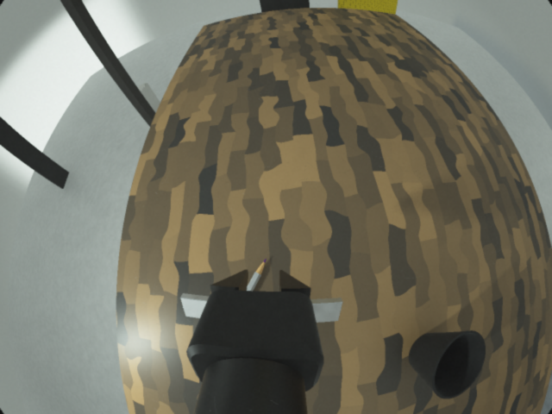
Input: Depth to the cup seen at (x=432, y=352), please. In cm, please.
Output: 15.3 cm.
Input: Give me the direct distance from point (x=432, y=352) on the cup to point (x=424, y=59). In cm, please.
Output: 77.6 cm.
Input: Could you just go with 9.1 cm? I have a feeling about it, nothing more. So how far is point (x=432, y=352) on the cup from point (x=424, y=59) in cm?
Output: 77.6 cm.
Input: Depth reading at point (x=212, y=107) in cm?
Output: 43.1 cm.
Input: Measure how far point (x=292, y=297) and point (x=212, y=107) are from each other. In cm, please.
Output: 44.6 cm.
